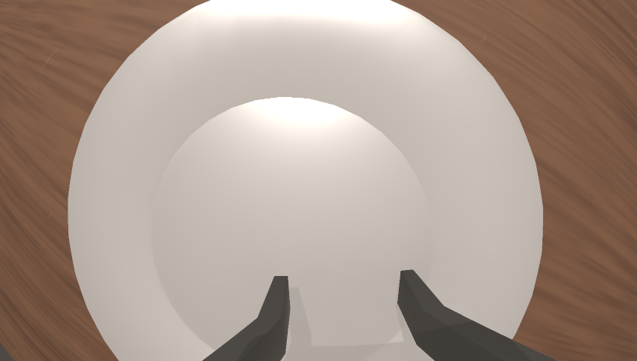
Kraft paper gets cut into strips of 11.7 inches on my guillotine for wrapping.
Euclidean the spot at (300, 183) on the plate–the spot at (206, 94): 2.1 inches
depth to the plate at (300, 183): 4.4 inches
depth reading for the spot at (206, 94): 4.4 inches
